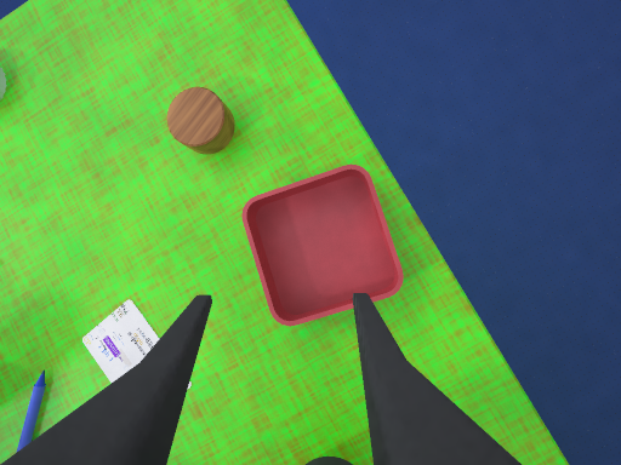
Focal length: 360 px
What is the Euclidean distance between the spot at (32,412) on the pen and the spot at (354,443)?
257mm
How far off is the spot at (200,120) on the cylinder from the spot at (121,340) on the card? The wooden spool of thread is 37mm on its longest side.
185mm
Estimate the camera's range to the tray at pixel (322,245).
275mm
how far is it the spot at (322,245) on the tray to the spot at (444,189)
770mm
